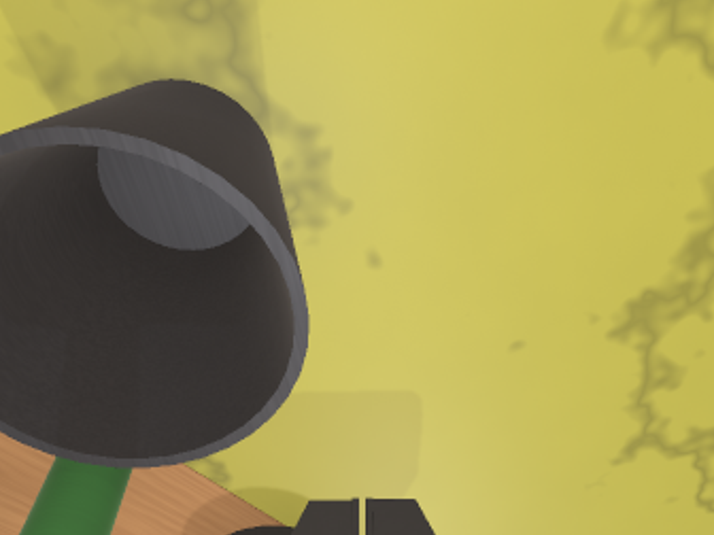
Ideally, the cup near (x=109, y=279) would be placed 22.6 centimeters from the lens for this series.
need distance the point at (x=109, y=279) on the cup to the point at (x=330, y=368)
8.8 centimeters
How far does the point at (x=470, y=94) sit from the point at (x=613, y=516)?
20.4 centimeters
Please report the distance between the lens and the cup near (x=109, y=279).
18.9 centimeters
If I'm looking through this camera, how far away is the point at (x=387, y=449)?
26.4 centimeters
